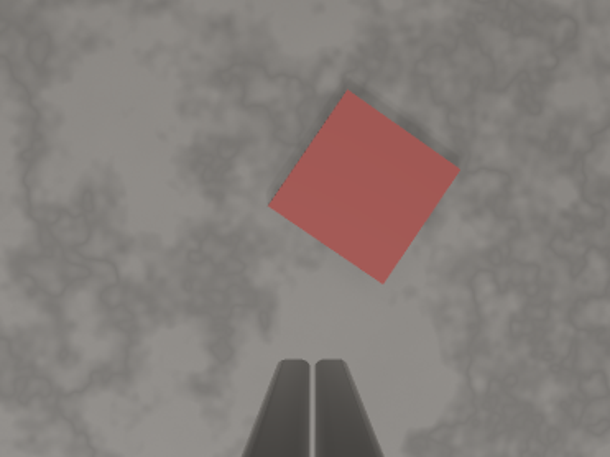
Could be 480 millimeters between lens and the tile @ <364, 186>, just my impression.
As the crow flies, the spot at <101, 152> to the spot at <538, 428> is 206 millimeters.
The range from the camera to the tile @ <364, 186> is 339 millimeters.
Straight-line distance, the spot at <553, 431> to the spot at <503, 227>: 86 millimeters.
